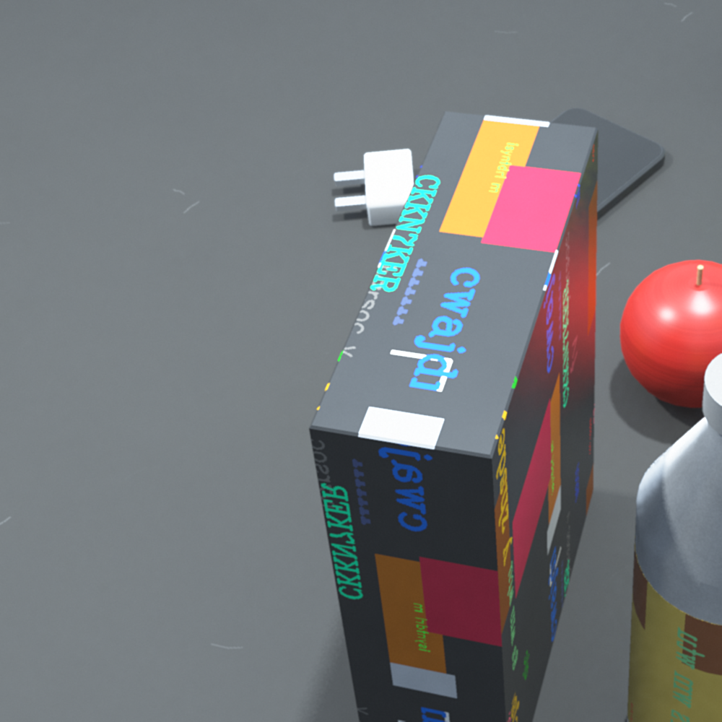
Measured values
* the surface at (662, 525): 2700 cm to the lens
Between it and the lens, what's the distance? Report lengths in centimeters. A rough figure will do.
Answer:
It looks closer to 54 cm, so I'd double-check that 2700 cm.
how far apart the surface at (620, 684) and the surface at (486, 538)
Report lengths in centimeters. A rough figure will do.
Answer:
About 18 cm
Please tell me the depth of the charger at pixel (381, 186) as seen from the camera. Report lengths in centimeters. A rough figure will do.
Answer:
About 89 cm
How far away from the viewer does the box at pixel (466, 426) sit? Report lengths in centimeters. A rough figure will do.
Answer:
About 50 cm
